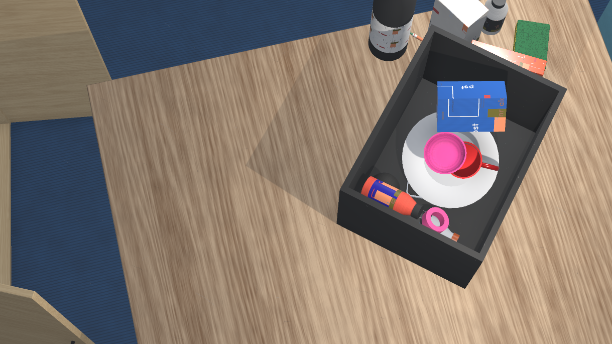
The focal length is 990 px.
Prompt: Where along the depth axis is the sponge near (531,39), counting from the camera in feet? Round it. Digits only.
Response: 7

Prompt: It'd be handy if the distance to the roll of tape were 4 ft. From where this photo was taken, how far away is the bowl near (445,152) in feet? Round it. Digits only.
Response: 6

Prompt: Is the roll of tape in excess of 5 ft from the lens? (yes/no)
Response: Yes

